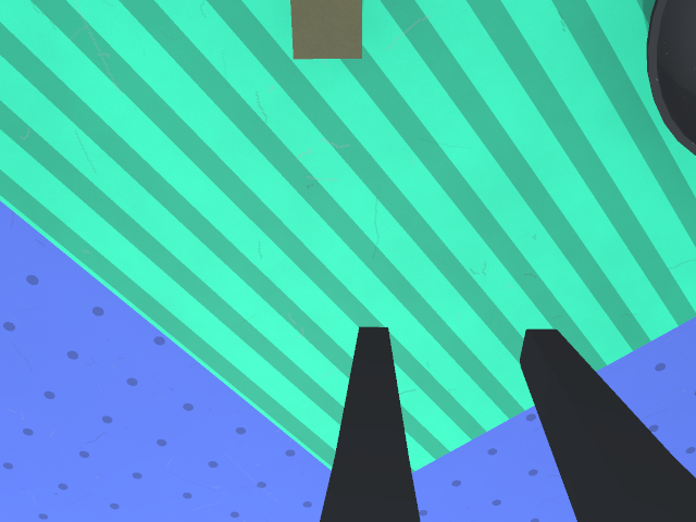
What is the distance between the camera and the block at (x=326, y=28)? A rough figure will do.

21 cm

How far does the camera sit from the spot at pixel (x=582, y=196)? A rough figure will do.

27 cm

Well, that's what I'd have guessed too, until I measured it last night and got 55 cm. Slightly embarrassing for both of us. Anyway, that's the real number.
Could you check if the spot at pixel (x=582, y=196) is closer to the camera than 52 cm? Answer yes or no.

no

